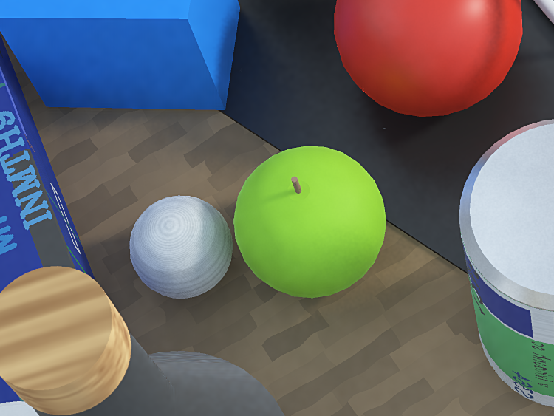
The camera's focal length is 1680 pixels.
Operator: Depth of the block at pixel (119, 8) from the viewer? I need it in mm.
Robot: 686 millimeters.
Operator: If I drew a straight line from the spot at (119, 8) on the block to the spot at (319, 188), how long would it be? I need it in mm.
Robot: 114 millimeters.
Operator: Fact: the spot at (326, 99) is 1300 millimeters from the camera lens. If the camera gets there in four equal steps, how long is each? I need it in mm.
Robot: 325 millimeters.
